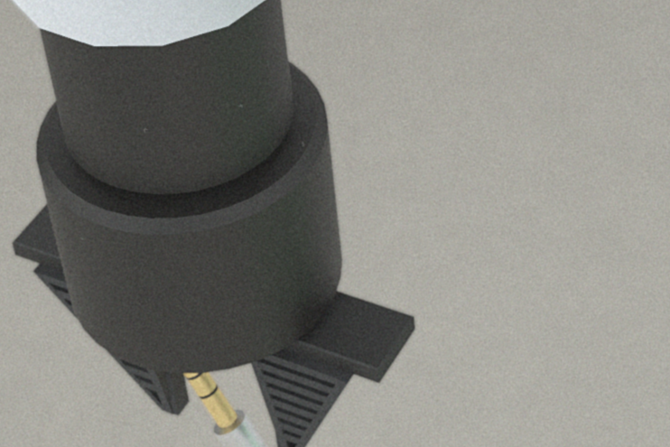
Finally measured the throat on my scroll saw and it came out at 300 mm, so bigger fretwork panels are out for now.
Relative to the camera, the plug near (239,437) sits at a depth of 579 mm.
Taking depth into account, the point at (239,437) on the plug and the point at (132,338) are 84 mm apart.
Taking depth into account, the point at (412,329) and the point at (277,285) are 45 mm apart.
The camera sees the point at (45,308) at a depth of 2102 mm.
